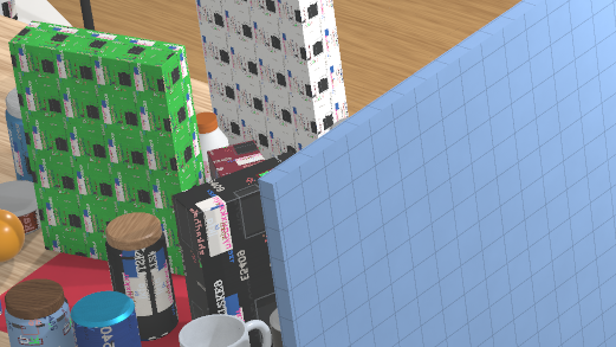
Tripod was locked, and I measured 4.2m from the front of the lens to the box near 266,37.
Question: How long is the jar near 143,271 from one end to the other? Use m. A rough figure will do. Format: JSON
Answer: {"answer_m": 0.1}

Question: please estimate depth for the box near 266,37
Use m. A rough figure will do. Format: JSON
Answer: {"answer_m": 4.2}

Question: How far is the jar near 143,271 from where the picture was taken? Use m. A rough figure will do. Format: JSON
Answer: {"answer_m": 4}

